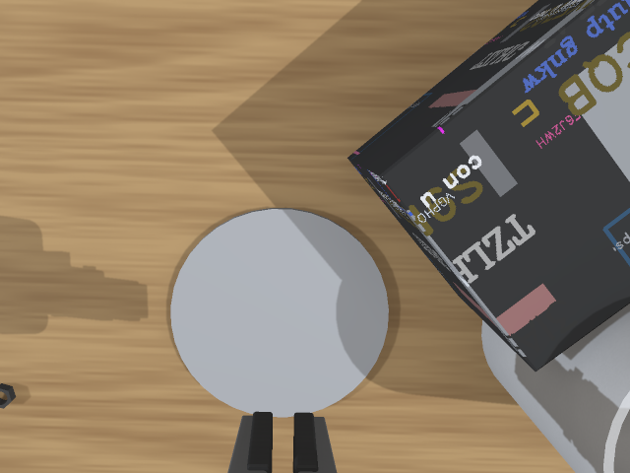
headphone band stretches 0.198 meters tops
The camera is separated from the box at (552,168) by 0.182 meters.
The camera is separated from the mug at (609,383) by 0.184 meters.
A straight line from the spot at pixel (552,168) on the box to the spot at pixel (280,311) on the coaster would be 0.137 meters long.
